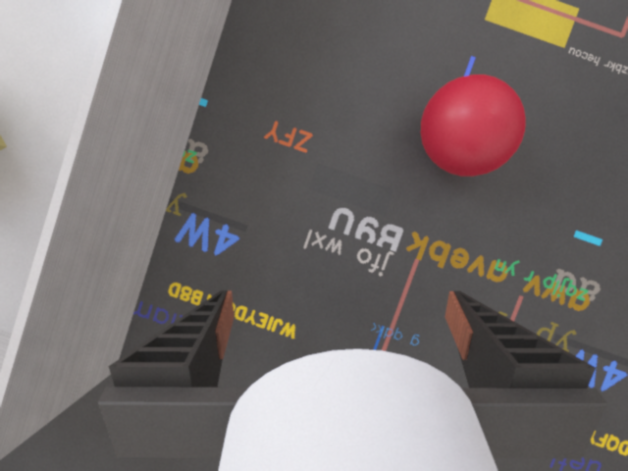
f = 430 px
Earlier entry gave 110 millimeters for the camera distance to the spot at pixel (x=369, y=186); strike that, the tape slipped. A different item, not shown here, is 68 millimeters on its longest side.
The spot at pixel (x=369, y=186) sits 211 millimeters from the camera.
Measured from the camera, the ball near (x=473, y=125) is 167 millimeters away.
